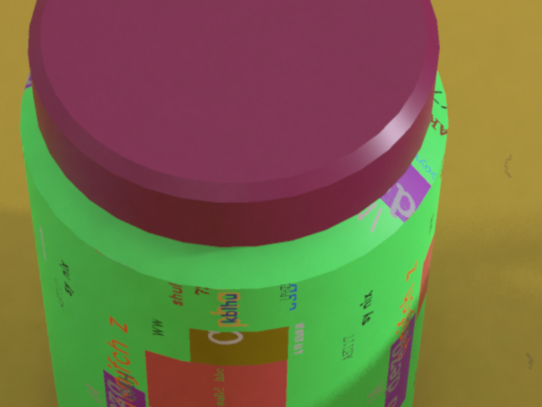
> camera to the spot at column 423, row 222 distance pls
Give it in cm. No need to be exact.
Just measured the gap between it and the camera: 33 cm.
Depth: 33 cm.
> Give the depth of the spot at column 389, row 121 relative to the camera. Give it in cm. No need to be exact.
Depth: 31 cm.
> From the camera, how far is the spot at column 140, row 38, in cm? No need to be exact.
The depth is 31 cm.
